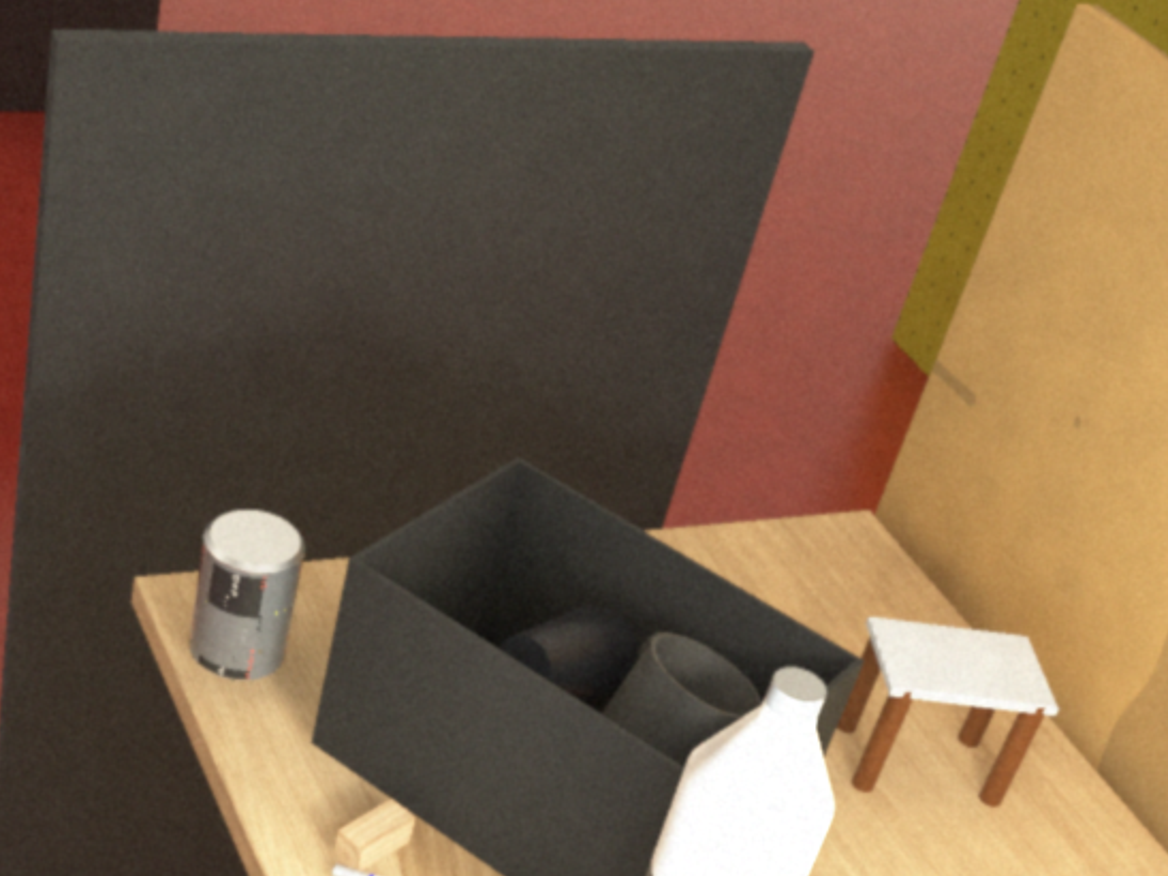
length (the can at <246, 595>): 13 cm
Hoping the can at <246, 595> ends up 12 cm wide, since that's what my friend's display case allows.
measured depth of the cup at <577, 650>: 141 cm
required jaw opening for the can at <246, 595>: 7 cm
